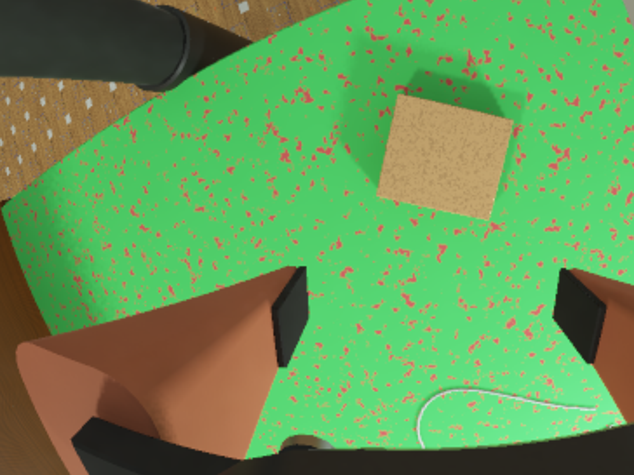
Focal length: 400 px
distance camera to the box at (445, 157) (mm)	306
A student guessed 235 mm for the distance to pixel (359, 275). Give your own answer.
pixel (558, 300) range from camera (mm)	94
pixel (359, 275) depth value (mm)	384
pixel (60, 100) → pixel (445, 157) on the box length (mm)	1830
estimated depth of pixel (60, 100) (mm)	1497
